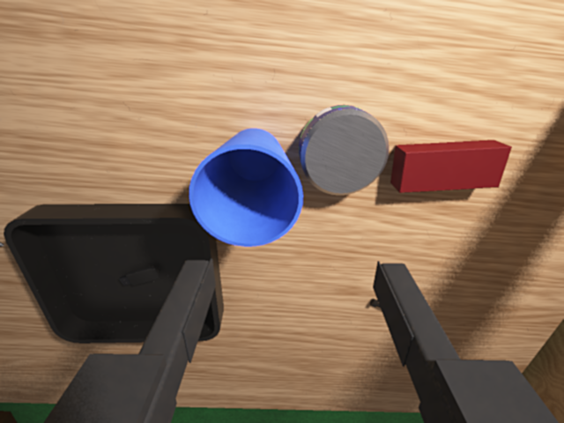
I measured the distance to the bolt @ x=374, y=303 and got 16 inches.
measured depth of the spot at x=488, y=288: 16.3 inches.
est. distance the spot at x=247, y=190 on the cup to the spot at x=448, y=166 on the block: 8.1 inches.
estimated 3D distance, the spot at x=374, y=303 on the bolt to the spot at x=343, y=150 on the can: 9.3 inches.
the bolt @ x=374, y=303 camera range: 16 inches.
